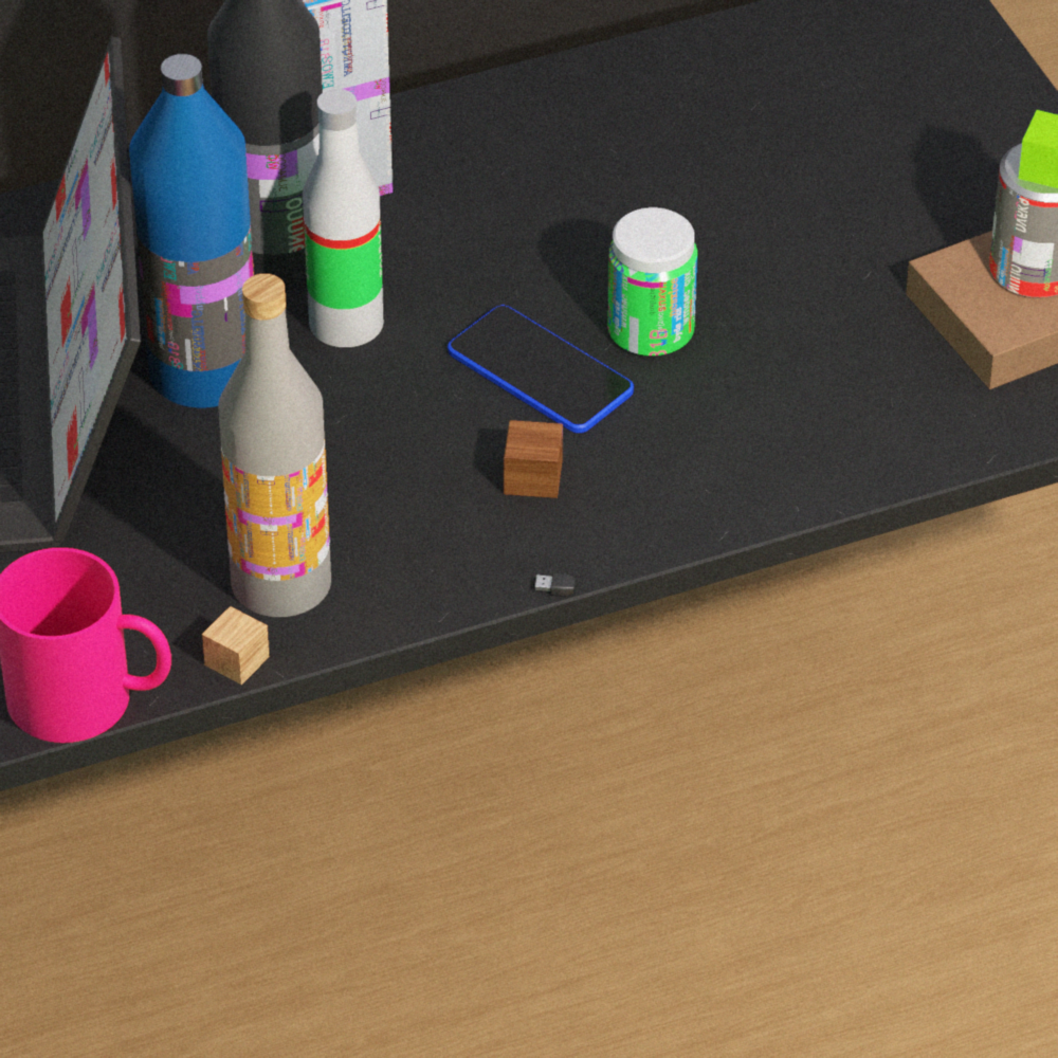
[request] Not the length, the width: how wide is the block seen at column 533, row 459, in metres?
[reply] 0.04 m
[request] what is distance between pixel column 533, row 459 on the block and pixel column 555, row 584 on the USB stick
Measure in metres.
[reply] 0.11 m
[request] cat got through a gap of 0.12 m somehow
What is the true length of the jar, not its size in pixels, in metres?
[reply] 0.12 m
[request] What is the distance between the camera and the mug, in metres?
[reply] 3 m
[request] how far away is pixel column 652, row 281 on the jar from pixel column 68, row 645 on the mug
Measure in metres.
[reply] 0.59 m
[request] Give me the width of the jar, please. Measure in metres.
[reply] 0.07 m
